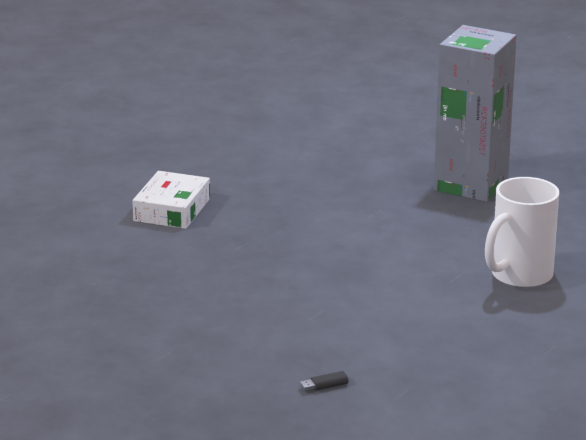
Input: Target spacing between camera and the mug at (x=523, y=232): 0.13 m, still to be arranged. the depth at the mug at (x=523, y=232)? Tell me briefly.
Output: Somewhere near 2.07 m.
